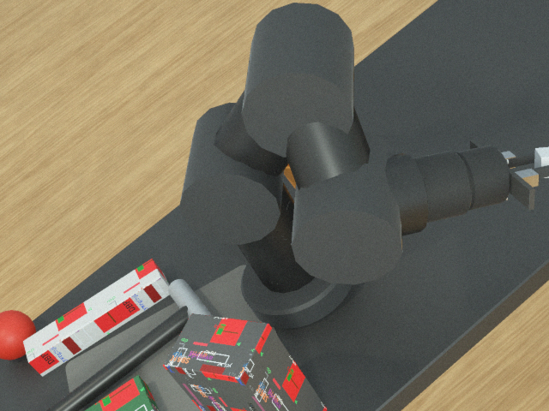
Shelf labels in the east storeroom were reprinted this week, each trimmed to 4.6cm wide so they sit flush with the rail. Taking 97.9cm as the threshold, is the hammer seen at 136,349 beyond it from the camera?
Yes
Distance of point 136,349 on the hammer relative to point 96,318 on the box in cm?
9cm
